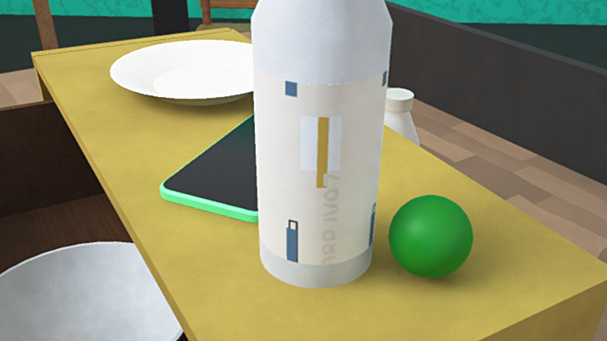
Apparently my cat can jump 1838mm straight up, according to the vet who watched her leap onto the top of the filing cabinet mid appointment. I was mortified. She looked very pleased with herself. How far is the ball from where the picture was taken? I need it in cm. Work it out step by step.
Physical span ≈ 4.1 cm
Edges: (388, 236), (472, 236)
Span in the image = 472 - 388 = 84 px
Focal length ≈ 600 px
Depth = focal length * physical span / span in the image = 600 * 4.1 / 84 = 29.3 cm
